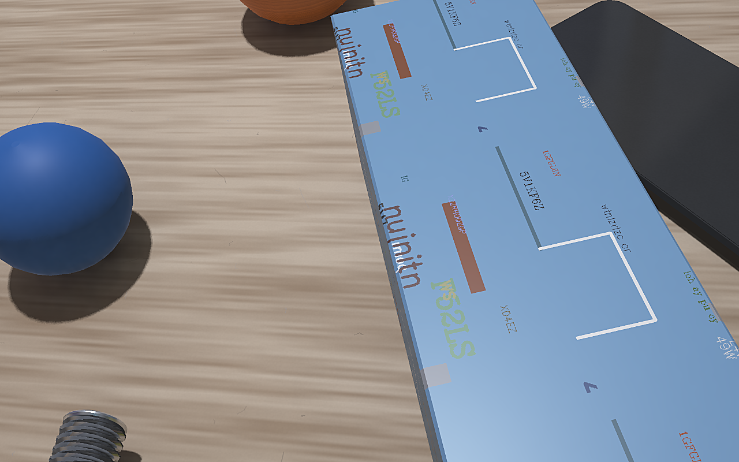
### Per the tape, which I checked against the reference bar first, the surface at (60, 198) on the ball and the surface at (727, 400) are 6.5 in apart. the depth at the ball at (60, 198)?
7.9 in

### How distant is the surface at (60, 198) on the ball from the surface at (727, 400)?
6.5 in

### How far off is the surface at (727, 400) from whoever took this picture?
4.6 in

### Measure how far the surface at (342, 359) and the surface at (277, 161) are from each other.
3.2 in

